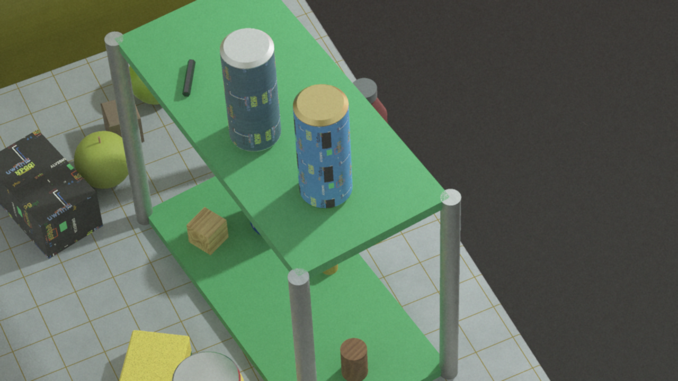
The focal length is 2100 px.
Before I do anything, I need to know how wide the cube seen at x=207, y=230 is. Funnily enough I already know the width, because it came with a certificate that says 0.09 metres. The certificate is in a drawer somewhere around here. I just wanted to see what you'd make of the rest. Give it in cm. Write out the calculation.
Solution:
True size ~ 9.0 cm (as stated)
There's nothing to calculate: the width is 9.0 cm.
